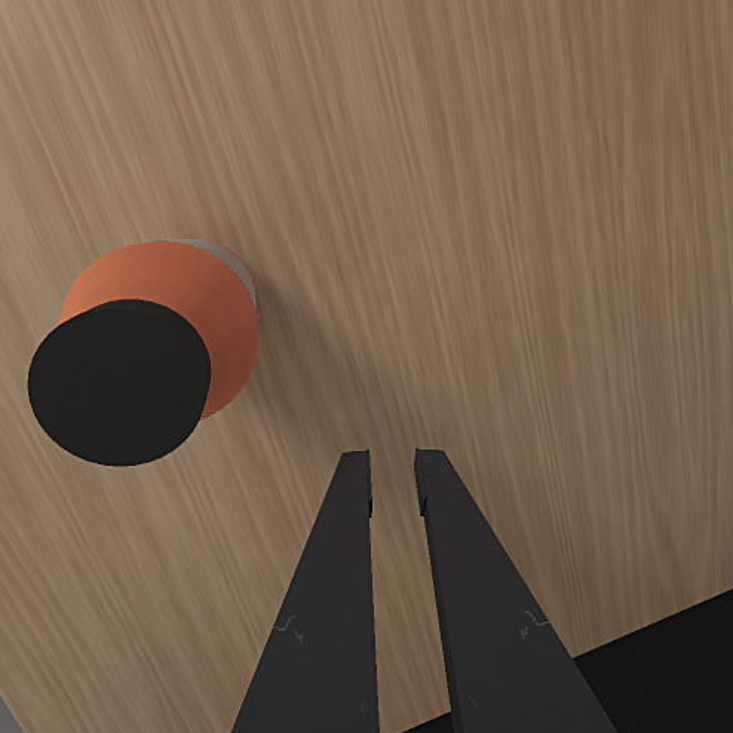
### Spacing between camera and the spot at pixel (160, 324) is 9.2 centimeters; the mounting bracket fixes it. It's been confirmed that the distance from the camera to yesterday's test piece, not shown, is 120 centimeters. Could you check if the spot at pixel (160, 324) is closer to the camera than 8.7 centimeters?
no

